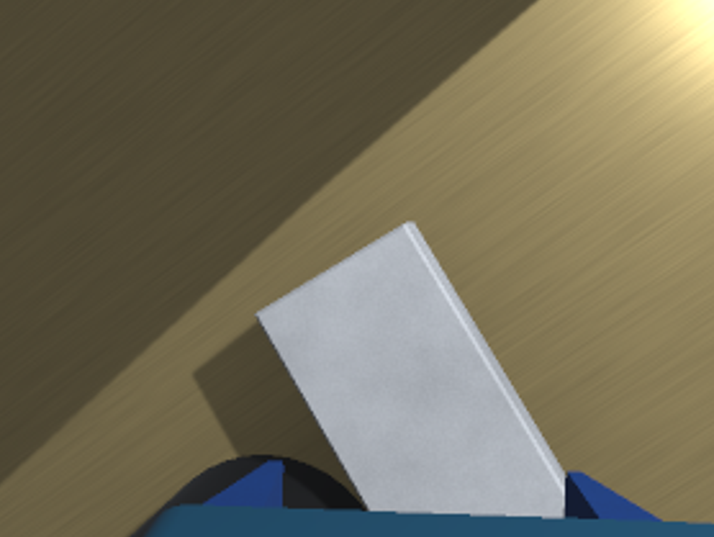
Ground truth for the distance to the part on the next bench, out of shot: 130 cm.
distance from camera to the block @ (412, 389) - 20 cm
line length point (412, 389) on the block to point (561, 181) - 8 cm
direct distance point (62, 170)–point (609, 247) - 19 cm
